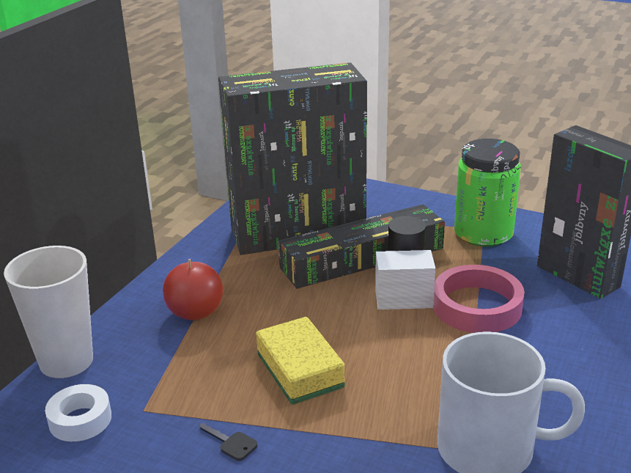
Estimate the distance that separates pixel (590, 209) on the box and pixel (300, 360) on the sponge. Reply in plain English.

Between pixel (590, 209) on the box and pixel (300, 360) on the sponge, the distance is 14 in.

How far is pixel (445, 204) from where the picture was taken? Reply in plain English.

Relative to the camera, pixel (445, 204) sits at a depth of 45.1 in.

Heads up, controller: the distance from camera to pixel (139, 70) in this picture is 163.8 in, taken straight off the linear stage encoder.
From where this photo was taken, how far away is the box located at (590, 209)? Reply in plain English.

The box located at (590, 209) has a depth from the camera of 36.2 in.

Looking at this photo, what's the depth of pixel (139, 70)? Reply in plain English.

The distance between the lens and pixel (139, 70) is 163.8 in.

